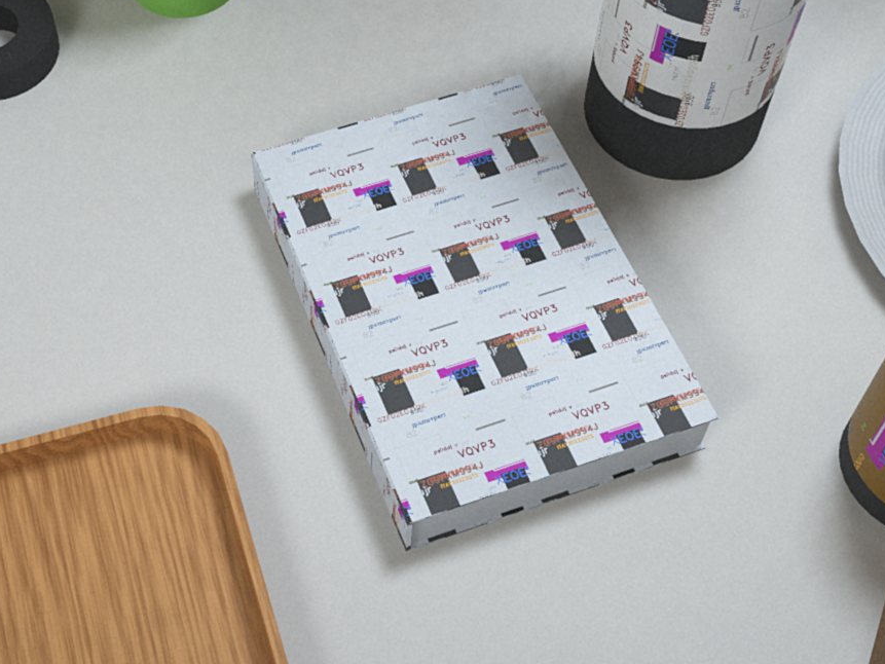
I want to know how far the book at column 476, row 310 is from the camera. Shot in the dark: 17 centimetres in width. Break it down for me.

True size: about 14.2 cm
Opposite edges: (328, 363), (616, 243)
Apparent size = sqrt((616 - 328)^2 + (363 - 243)^2) = 312 px
Focal length: about 1470 px
Depth = focal length * true size / apparent size = 1470 * 14.2 / 312 = 66.9 cm
